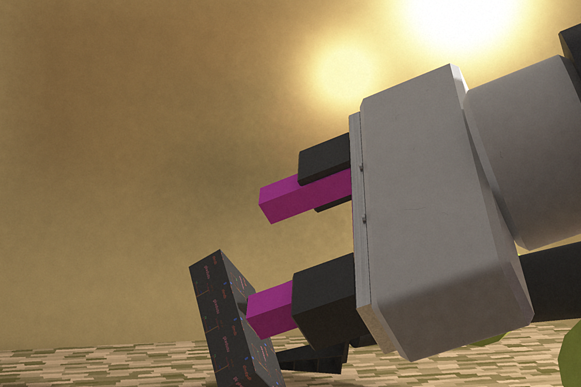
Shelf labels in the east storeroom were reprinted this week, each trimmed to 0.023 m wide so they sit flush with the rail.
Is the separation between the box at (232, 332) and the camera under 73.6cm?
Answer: no
